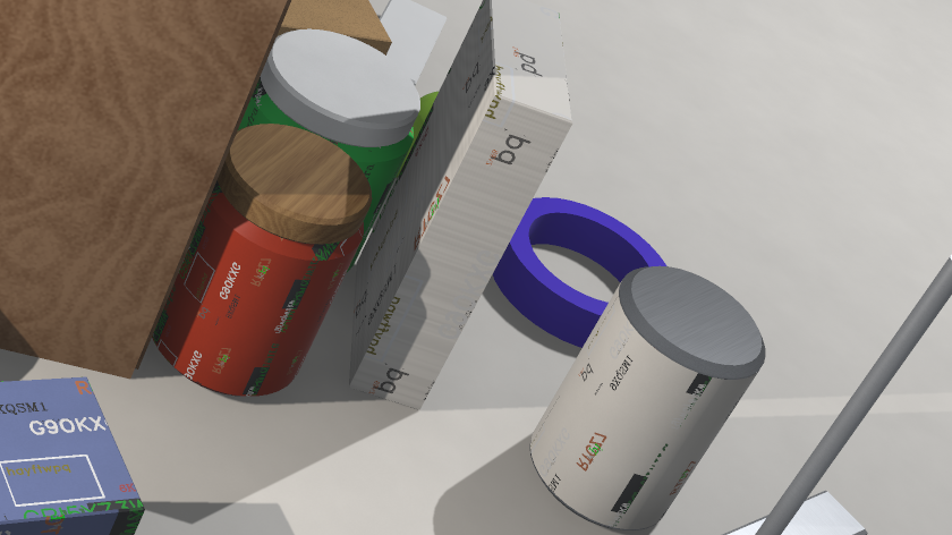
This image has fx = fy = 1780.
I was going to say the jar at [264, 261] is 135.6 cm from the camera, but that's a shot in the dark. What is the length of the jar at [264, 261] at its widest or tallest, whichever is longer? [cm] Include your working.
Distance from the camera: about 81.9 cm
Opposite edges: (214, 390), (319, 136)
Size in the image = sqrt((319 - 214)^2 + (390 - 136)^2) = 275 px
Actual size = distance from the camera * size in the image / focal length = 81.9 * 275 / 1780 = 12.7 cm
